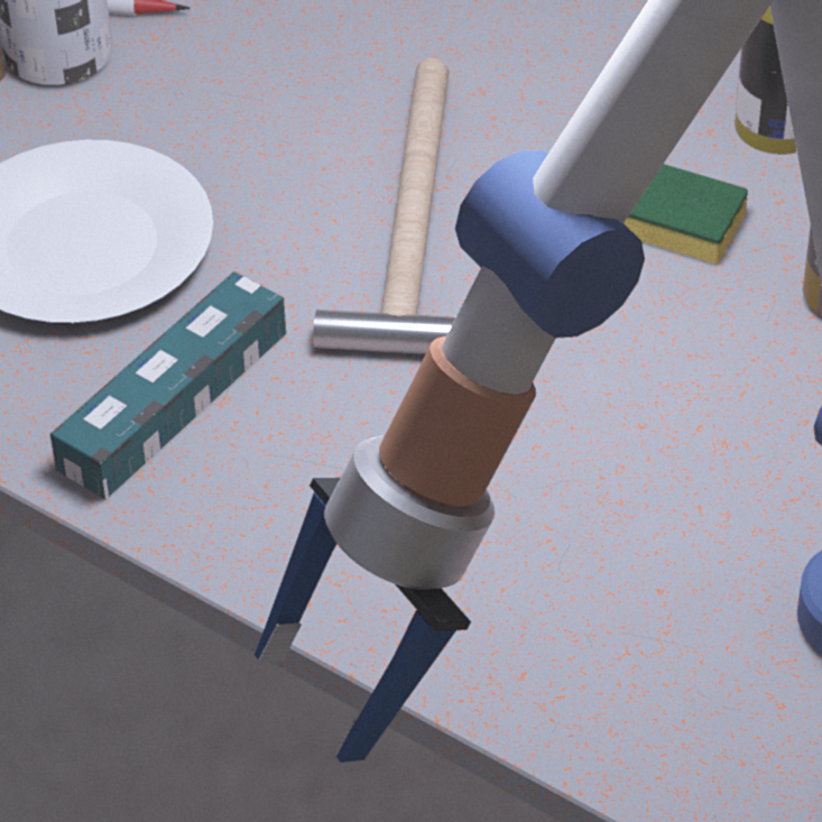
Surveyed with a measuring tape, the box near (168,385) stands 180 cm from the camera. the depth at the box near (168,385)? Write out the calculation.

Depth = 180.0 cm (given)
No estimate is needed, so the answer is 180.0 cm.
